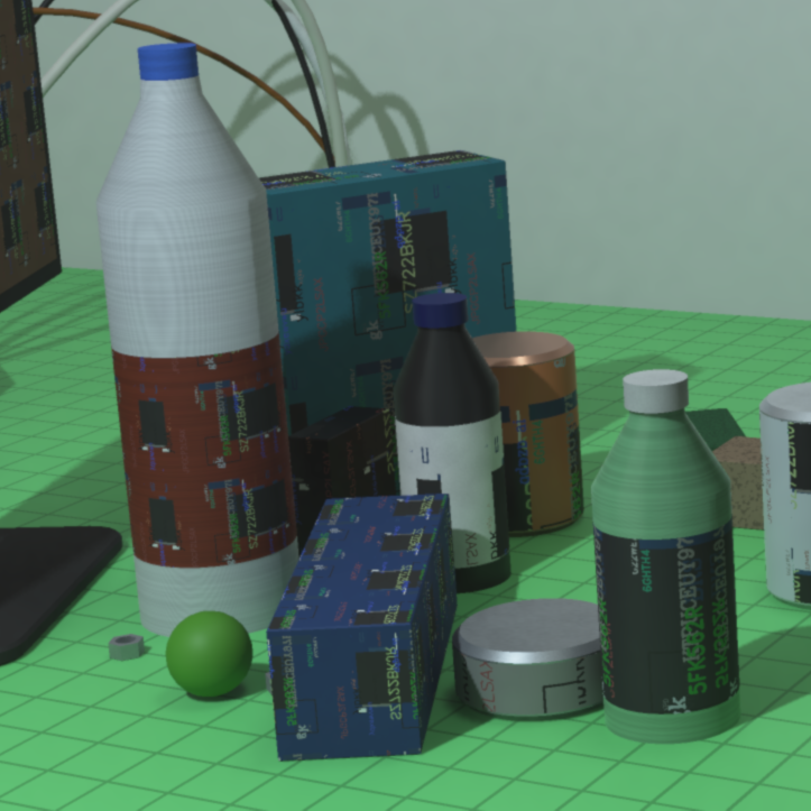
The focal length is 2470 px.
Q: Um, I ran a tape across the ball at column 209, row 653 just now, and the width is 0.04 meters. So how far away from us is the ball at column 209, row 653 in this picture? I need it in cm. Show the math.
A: True span = 4.0 cm, as given
Edges: (178, 684), (240, 622)
Apparent span = √((240 - 178)² + (684 - 622)²) = 88 px
Distance from the camera = focal length · true span / apparent span = 2470 · 4.0 / 88 = 112.3 cm
